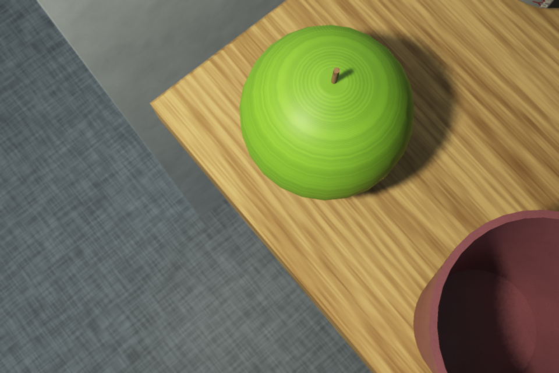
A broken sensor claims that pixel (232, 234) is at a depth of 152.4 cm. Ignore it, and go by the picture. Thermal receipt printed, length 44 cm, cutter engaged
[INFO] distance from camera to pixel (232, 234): 111 cm
